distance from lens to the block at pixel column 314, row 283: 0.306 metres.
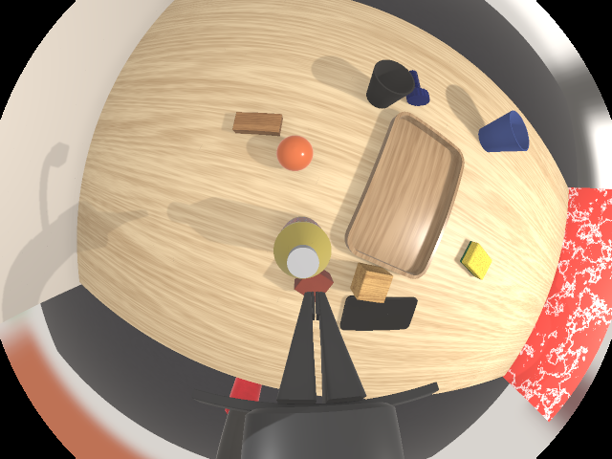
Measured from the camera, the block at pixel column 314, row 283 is 0.306 metres away.
